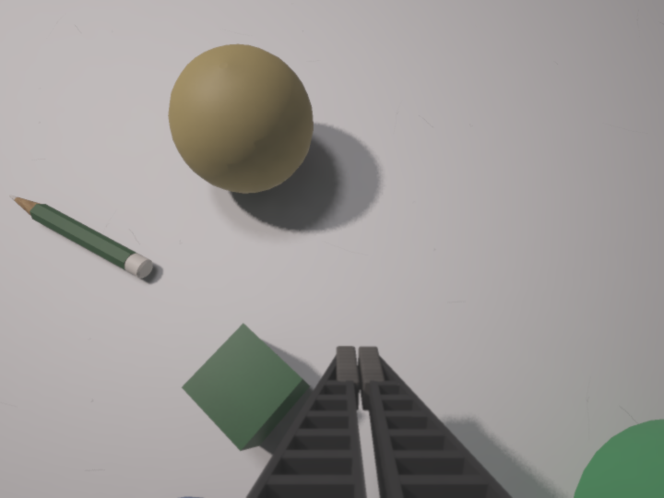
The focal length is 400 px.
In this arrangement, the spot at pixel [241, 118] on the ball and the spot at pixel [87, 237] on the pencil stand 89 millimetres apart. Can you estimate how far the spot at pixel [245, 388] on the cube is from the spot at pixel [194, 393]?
approximately 16 millimetres
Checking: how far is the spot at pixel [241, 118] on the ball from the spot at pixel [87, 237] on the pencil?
89 millimetres
